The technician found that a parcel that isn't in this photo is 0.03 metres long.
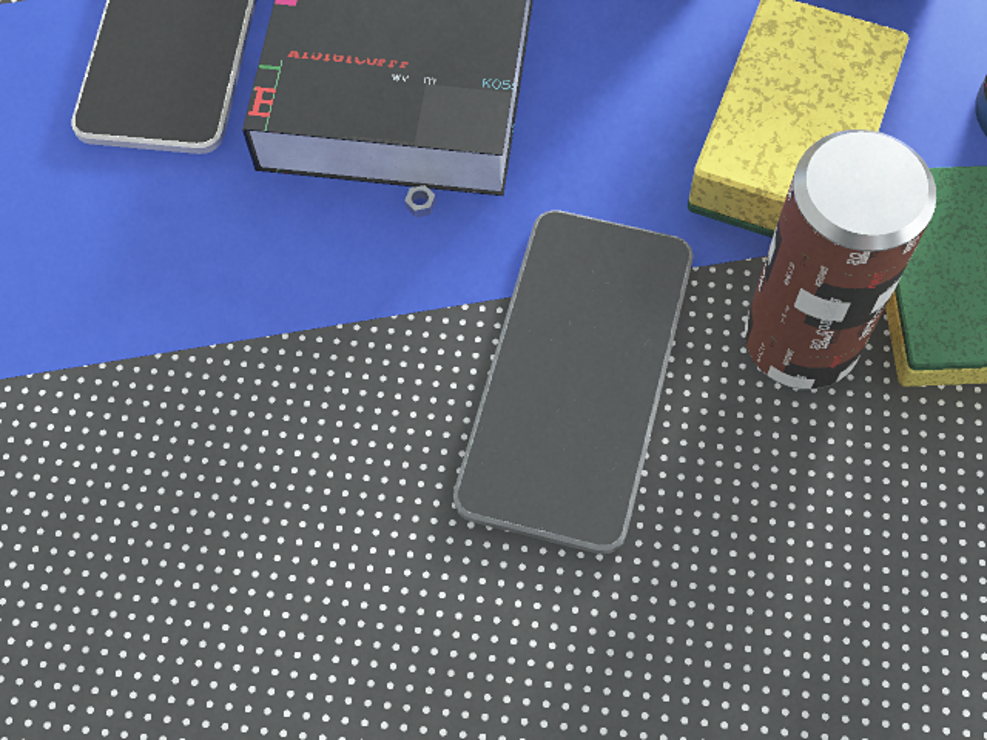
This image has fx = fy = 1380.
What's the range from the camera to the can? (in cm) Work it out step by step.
True span ≈ 5.2 cm
Endpoints: (776, 230), (893, 288)
Span in the image = sqrt((893 - 776)^2 + (288 - 230)^2) = 131 px
Distance = focal length * true span / span in the image = 1380 * 5.2 / 131 = 54.8 cm
